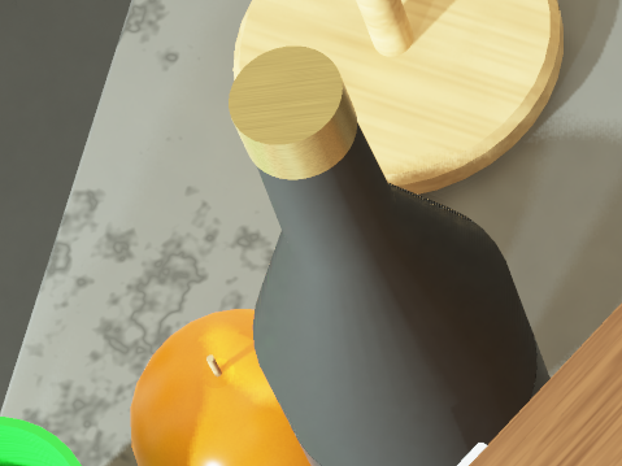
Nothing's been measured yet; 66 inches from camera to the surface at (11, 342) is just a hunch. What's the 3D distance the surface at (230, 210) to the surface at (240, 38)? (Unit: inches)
2.6 inches
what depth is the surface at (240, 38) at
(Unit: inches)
49.5 inches
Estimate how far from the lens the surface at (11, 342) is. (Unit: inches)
80.5 inches
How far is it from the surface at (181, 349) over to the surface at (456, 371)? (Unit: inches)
7.7 inches
